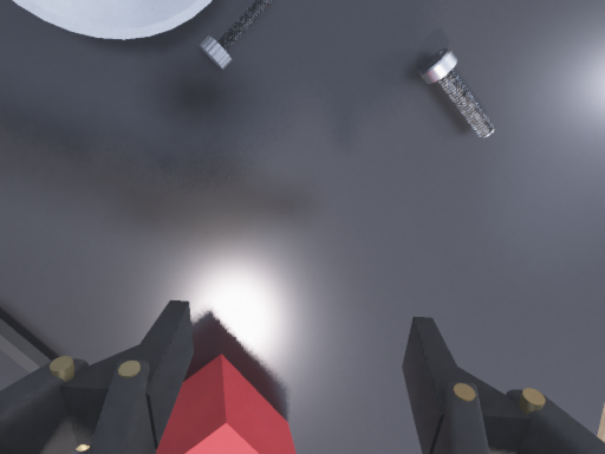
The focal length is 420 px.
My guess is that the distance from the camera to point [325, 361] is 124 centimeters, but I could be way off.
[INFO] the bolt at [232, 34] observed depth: 16 centimeters
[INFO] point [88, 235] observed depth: 18 centimeters
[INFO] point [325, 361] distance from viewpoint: 22 centimeters
